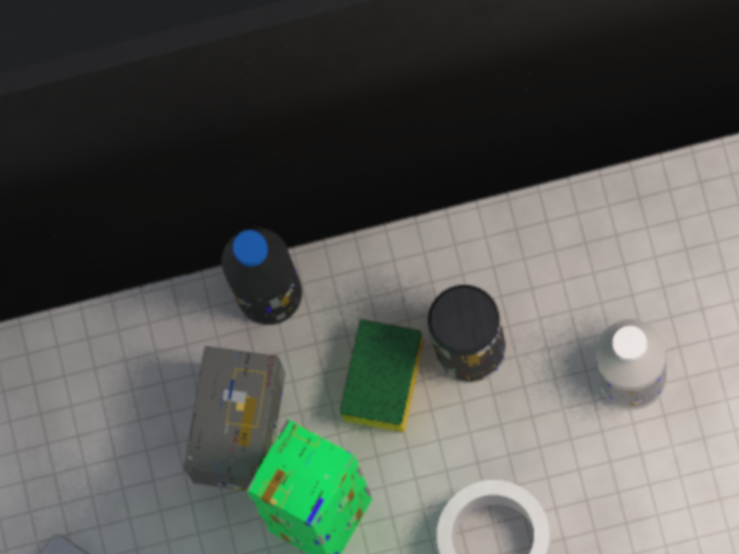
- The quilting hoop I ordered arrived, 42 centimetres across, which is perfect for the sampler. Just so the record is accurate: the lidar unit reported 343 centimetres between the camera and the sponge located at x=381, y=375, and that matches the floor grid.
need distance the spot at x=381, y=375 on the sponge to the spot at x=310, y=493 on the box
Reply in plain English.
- It comes to 19 centimetres.
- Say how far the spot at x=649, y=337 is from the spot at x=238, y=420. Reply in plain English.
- Straight line: 33 centimetres.
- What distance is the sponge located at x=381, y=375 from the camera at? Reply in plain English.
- The depth is 343 centimetres.
